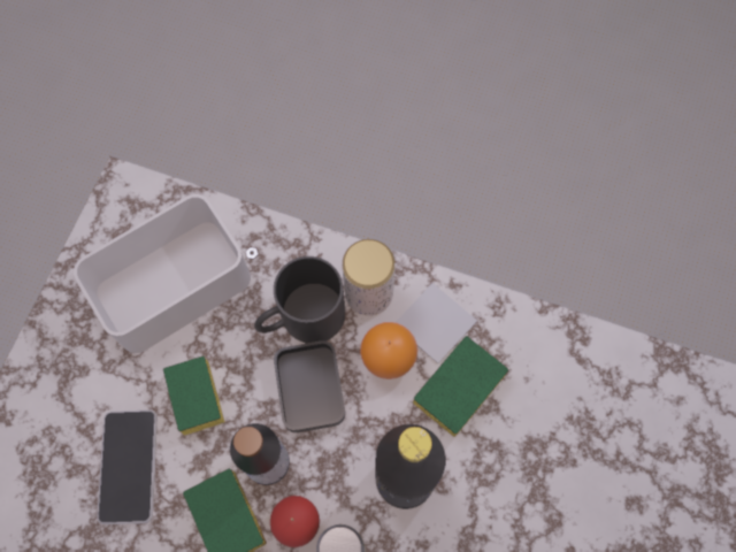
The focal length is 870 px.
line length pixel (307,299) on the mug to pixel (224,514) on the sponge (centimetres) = 30
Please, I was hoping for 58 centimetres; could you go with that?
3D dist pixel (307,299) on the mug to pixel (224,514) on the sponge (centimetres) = 30
